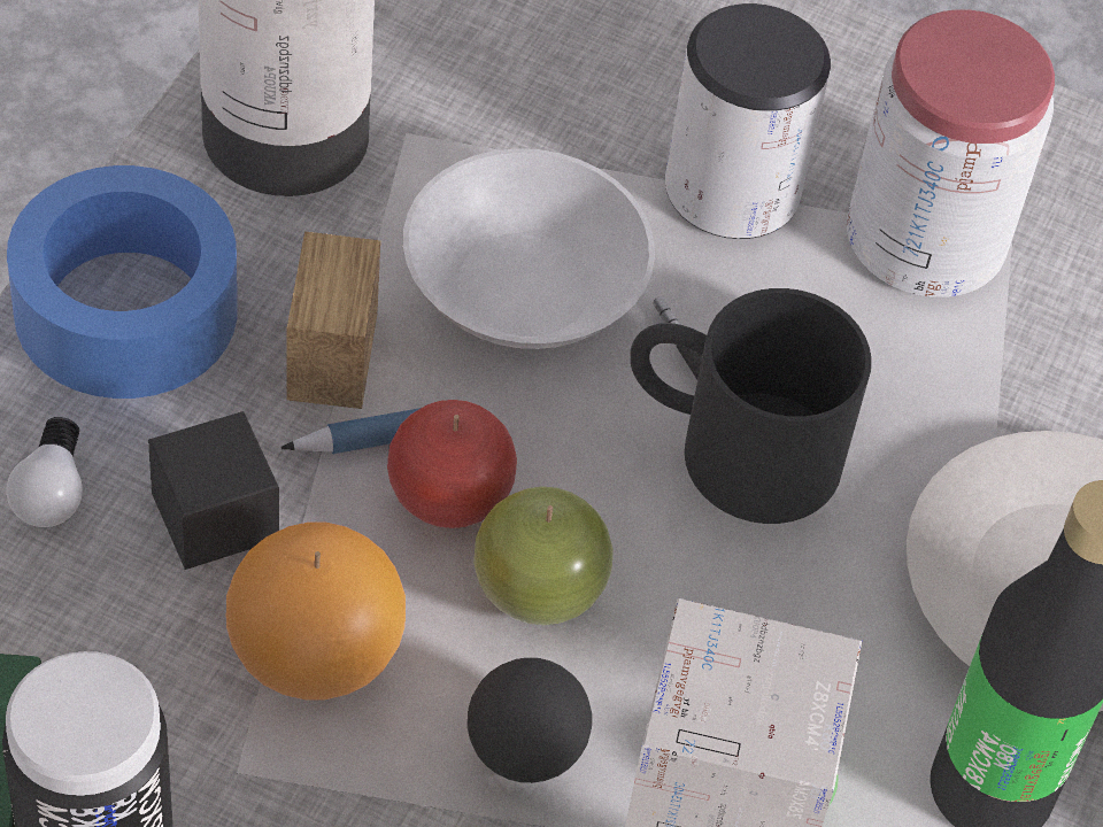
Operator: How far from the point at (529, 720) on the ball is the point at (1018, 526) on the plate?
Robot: 29.3 cm
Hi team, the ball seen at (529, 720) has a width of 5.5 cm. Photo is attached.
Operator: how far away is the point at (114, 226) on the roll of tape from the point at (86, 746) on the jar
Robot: 37.4 cm
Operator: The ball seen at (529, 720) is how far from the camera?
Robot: 124.3 cm
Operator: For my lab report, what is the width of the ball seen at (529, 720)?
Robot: 5.5 cm
